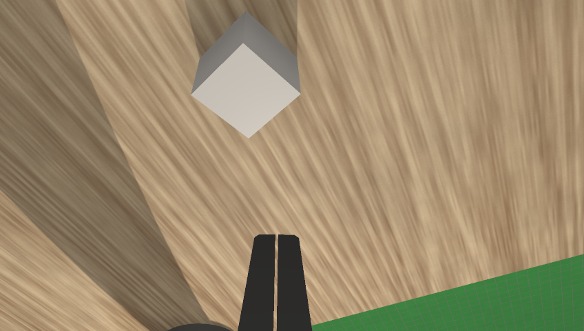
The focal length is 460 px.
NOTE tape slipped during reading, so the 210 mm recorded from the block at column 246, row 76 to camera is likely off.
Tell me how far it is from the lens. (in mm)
The camera depth at the block at column 246, row 76 is 239 mm.
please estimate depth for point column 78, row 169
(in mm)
The range from the camera to point column 78, row 169 is 328 mm.
